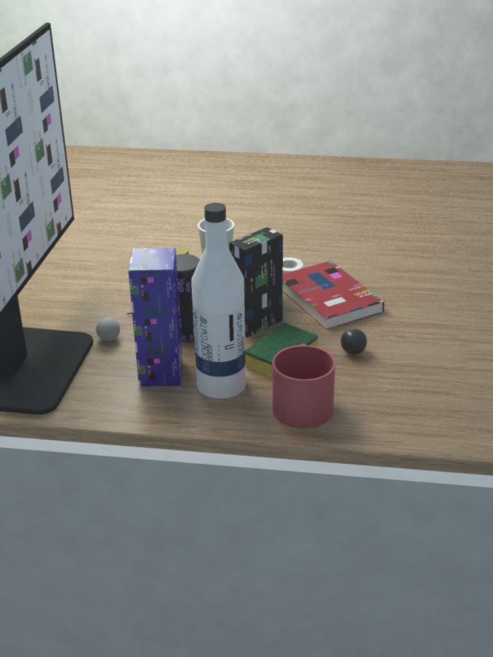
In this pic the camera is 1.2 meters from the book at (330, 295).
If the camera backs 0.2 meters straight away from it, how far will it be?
It works out to 1.4 meters.
